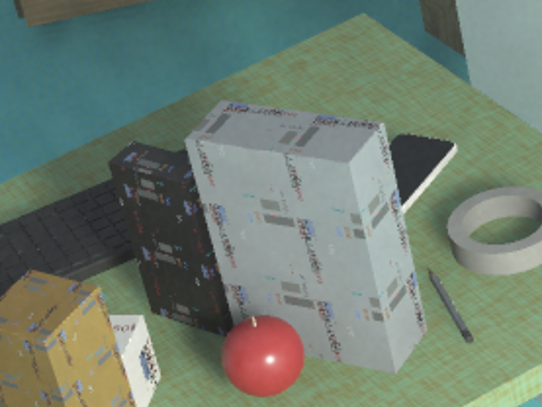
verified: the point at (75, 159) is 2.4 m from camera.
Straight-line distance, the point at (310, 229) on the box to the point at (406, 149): 0.35 m.
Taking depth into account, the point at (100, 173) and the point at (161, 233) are 0.32 m apart.
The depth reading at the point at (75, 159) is 2.4 m.
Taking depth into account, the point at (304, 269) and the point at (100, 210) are 0.36 m apart.
